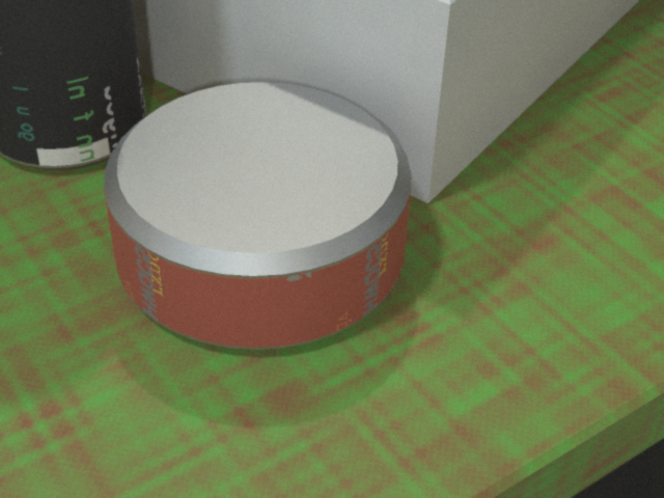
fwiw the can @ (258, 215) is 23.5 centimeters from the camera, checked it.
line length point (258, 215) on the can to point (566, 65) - 14.7 centimeters.
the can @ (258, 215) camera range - 23.5 centimeters.
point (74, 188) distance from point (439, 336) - 11.1 centimeters.
